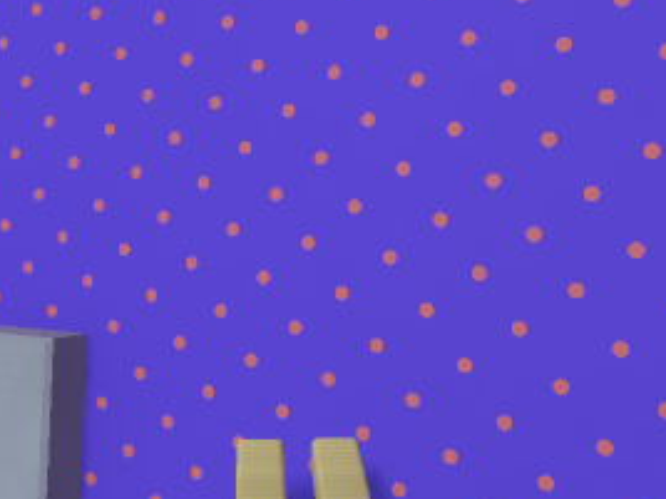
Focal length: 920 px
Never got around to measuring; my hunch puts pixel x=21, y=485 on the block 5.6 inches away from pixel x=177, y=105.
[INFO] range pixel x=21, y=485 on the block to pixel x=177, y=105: 3.5 inches.
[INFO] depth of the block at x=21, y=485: 7.8 inches.
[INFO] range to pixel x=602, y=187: 6.7 inches.
